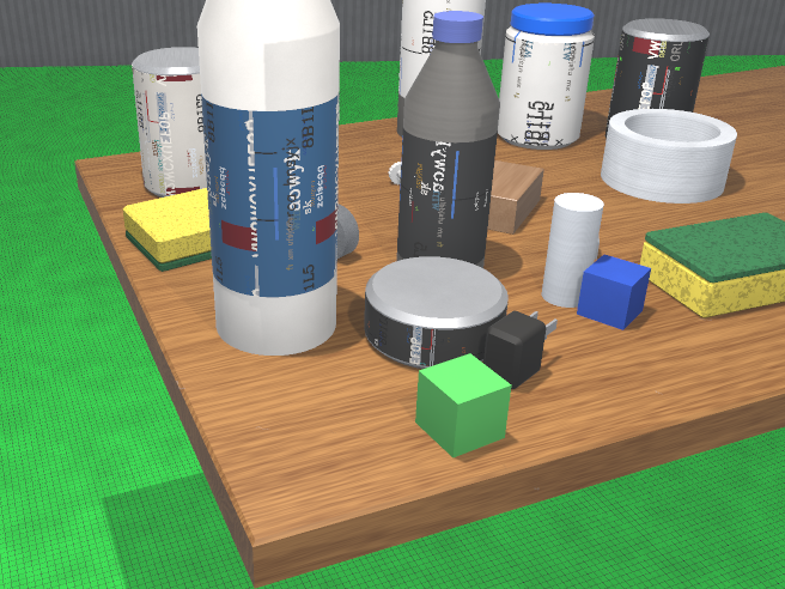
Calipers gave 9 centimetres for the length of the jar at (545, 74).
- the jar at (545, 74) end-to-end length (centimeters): 9
